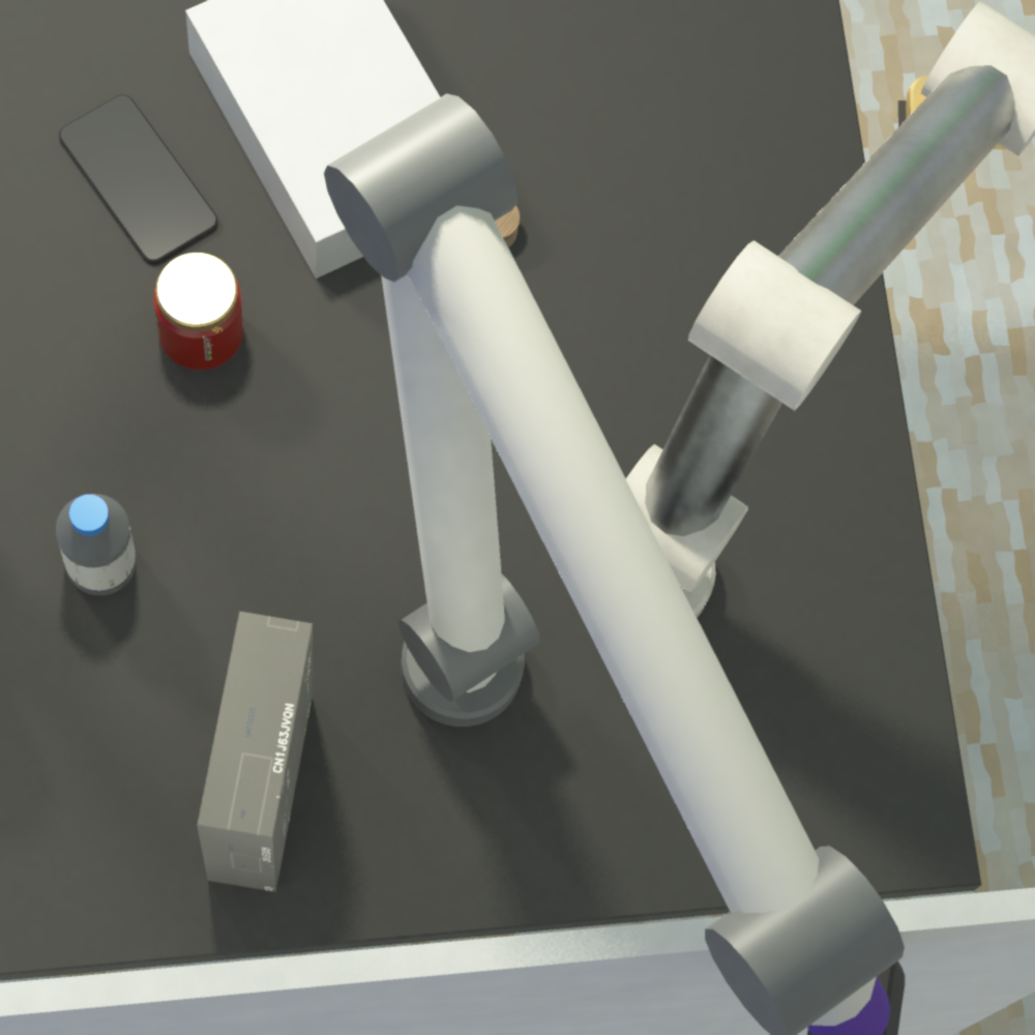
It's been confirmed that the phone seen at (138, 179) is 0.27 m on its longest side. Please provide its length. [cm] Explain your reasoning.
True size = 27.0 cm (given)
There's nothing to calculate: the length is 27.0 cm.
